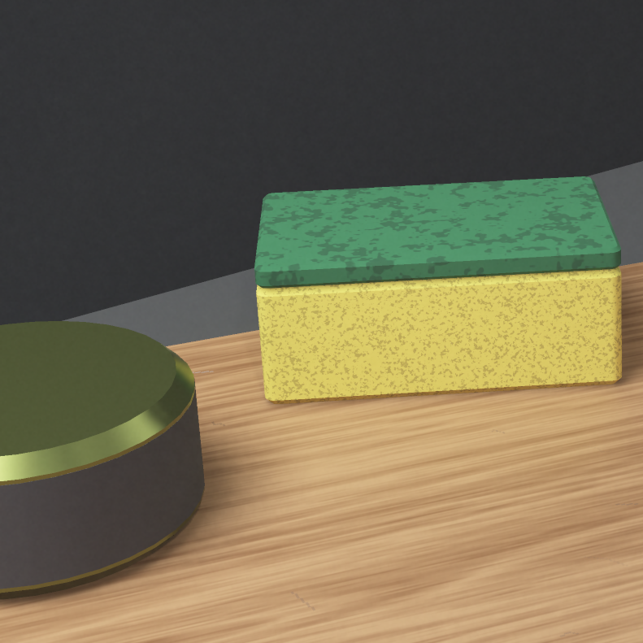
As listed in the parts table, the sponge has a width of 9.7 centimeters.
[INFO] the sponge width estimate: 9.7 centimeters
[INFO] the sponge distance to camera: 49.7 centimeters
